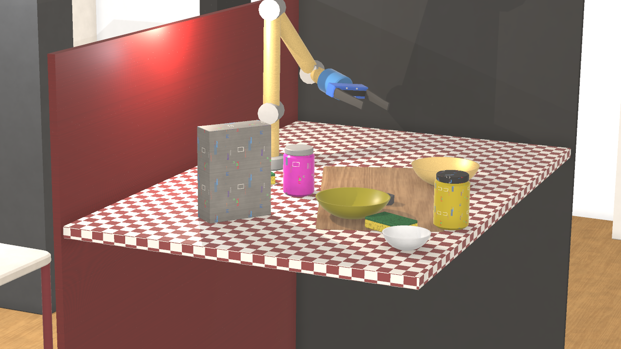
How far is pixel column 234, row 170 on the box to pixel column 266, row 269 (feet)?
around 3.5 feet
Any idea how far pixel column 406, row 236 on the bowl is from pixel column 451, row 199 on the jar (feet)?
around 0.5 feet
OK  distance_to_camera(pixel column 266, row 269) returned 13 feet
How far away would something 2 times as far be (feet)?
26 feet
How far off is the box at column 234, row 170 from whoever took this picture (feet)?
around 9.9 feet
